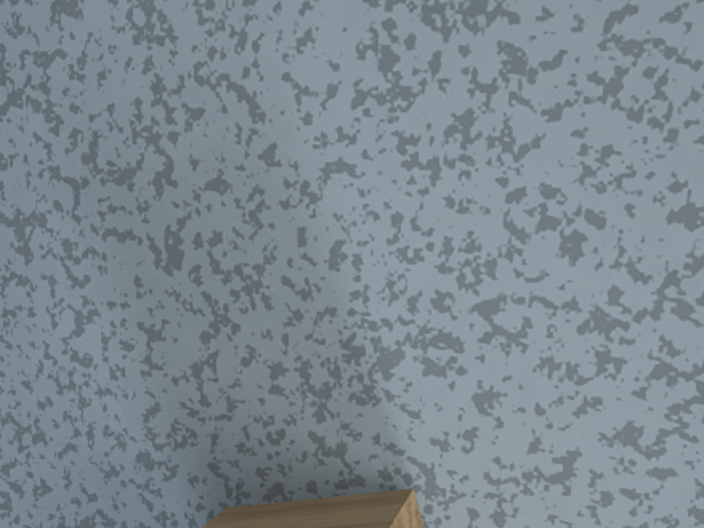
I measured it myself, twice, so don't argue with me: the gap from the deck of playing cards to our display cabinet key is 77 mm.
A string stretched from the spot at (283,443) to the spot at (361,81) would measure 86 mm.
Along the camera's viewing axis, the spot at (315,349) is 158 mm out.
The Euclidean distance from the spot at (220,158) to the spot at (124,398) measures 70 mm.
